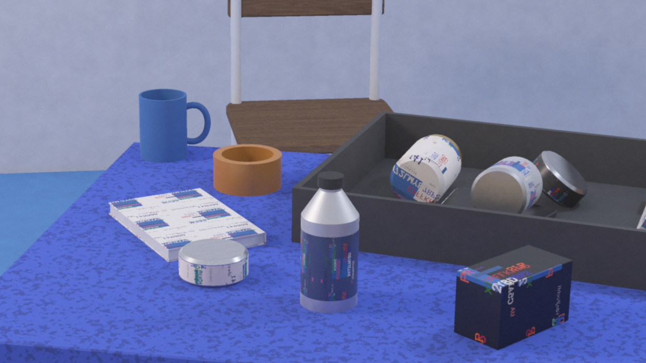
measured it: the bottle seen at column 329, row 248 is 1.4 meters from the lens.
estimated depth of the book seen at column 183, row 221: 1.62 meters
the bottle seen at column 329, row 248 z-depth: 1.4 meters
